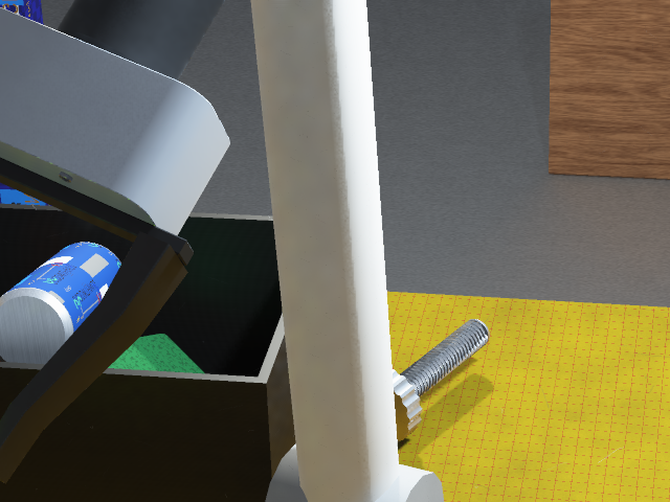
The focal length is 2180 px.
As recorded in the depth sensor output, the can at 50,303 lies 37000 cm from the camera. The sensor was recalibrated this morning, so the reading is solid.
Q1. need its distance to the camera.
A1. It looks closer to 126.7 cm, so I'd double-check that 37000 cm.

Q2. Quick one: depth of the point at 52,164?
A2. 74.5 cm

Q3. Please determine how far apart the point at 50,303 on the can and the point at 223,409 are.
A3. 12.5 cm

